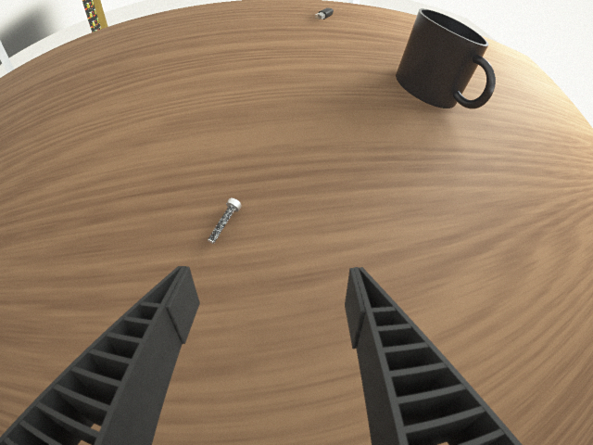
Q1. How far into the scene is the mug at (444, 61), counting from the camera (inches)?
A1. 8.2 inches

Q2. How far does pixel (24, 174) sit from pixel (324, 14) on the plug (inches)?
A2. 18.3 inches

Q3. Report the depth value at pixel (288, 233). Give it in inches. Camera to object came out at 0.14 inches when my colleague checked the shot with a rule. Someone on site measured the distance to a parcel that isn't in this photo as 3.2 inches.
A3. 0.14 inches can't be right. It looks like about 6.7 inches.

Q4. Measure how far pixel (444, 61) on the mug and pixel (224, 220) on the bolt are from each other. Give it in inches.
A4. 10 inches

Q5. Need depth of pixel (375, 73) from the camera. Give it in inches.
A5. 10.9 inches

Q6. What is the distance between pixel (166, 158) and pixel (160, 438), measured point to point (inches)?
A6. 7.6 inches

